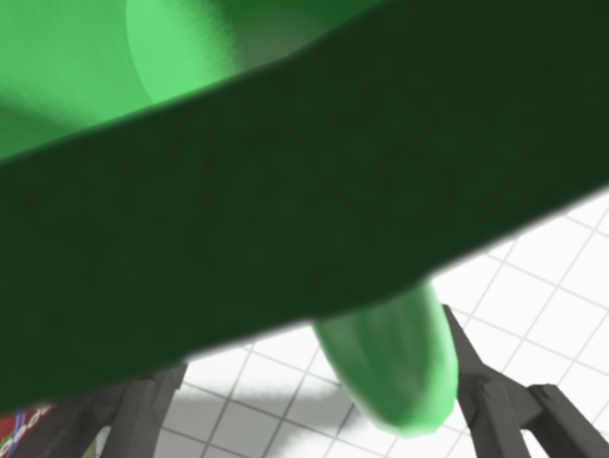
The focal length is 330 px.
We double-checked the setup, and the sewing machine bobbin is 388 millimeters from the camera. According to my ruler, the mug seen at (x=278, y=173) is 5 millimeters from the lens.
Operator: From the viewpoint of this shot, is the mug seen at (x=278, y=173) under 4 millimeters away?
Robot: no
